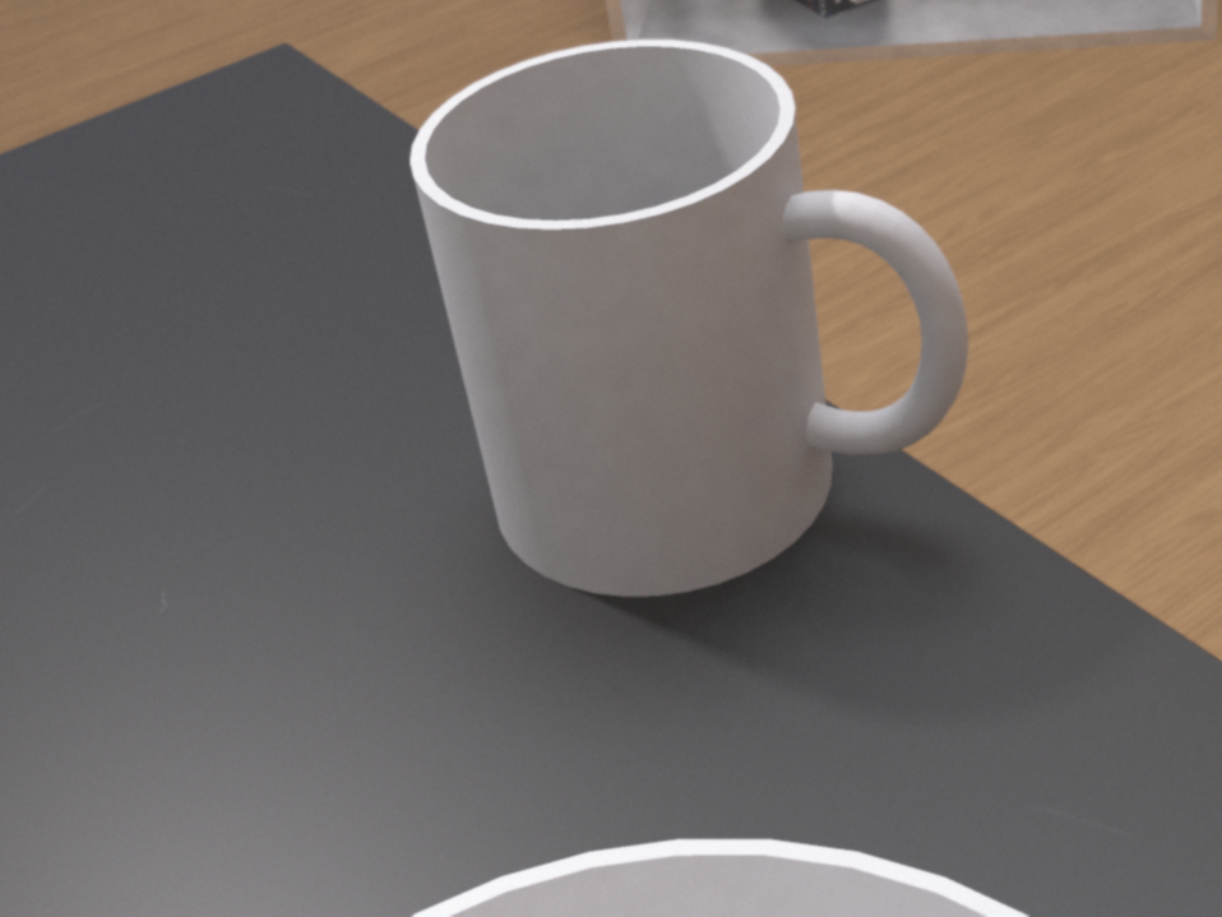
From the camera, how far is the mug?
14.6 inches.
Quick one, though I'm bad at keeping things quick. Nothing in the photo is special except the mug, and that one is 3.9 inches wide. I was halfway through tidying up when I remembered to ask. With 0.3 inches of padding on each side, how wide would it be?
4.5 inches.
